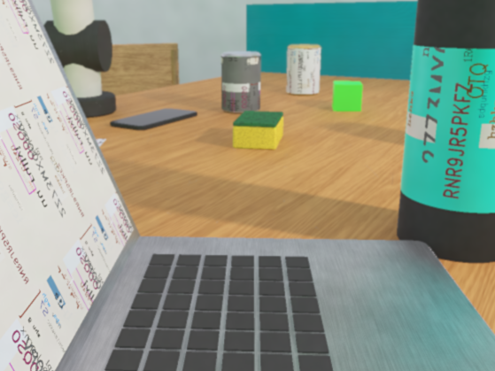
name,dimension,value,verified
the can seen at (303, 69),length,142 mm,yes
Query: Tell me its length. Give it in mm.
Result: 142 mm
